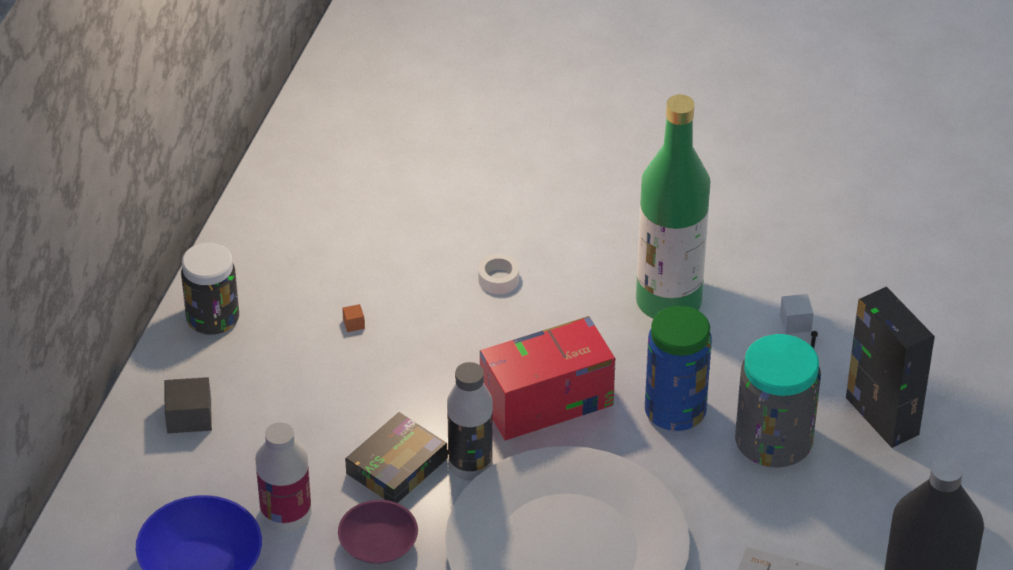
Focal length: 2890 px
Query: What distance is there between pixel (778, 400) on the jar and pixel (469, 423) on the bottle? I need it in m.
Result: 0.33 meters.
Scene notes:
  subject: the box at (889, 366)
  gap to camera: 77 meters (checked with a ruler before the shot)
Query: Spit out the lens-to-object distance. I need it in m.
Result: 77 meters can't be right. It looks like about 3.09 meters.
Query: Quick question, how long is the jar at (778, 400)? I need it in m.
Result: 0.15 meters.
